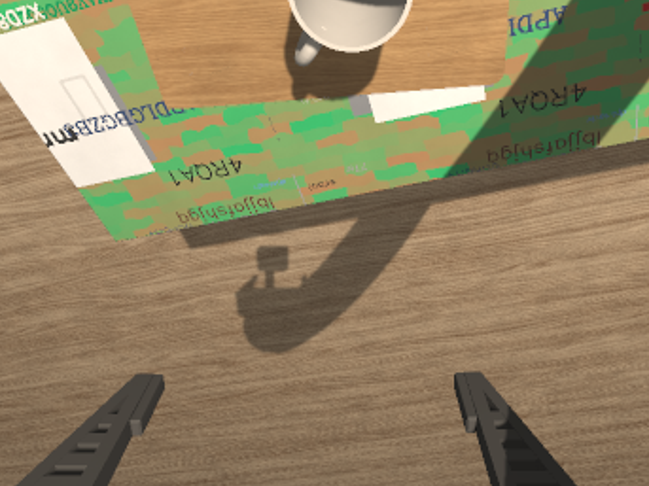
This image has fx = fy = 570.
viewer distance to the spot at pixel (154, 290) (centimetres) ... 170.9
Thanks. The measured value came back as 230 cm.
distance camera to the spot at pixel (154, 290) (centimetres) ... 230
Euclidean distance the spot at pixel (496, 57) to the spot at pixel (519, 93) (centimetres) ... 5.3
